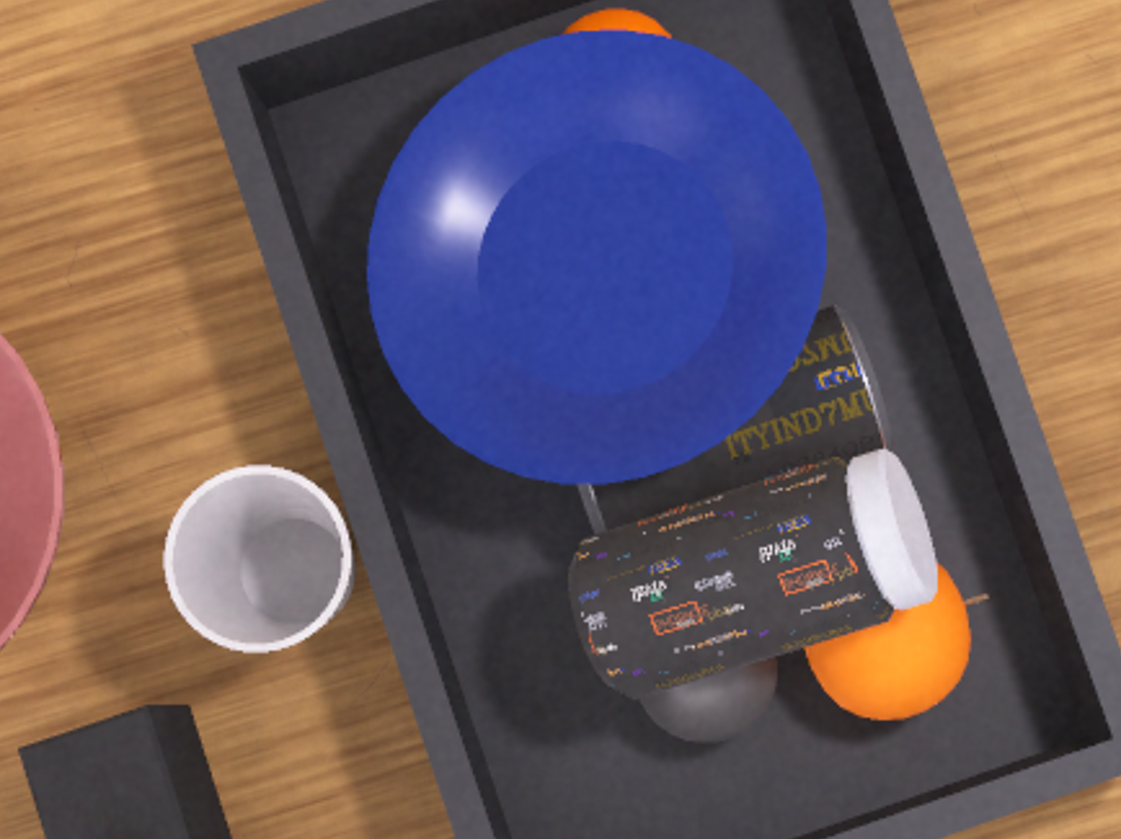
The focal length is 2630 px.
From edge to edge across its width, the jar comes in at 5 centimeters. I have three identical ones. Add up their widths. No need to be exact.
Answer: 15 centimeters
